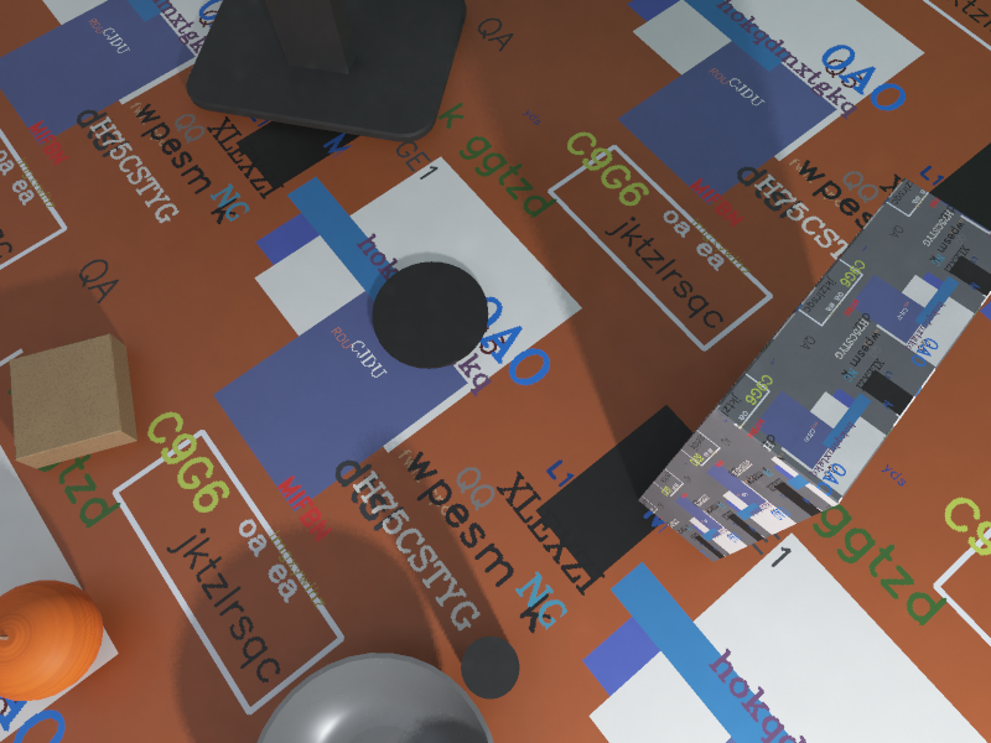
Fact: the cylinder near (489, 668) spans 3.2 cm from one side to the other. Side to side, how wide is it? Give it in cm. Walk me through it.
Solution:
Real size ≈ 3.2 cm (from the question)
Answer: 3.2 cm
